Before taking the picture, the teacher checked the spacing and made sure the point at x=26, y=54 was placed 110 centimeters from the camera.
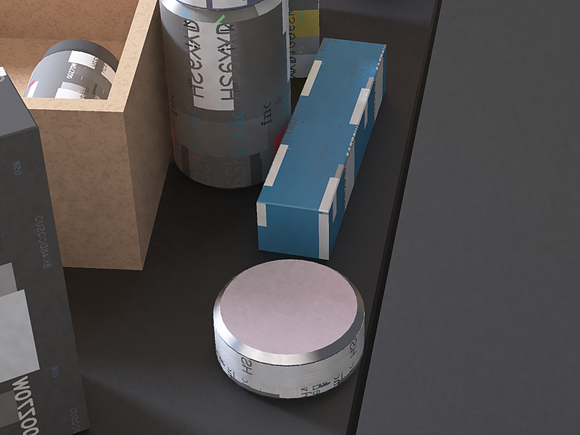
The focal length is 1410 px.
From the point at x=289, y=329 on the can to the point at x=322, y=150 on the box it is 16.4 centimeters.
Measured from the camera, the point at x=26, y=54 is 110 centimeters away.
